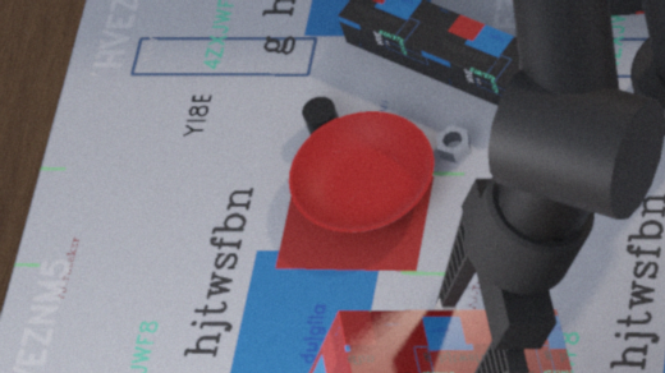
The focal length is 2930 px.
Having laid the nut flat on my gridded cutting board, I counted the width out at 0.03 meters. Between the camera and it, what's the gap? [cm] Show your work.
True span ≈ 3.0 cm, as given
Edges: (437, 145), (469, 142)
Span in the image = √((469 - 437)² + (145 - 142)²) = 32 px
Distance from the camera = focal length · true span / span in the image = 2930 · 3.0 / 32 = 274.7 cm
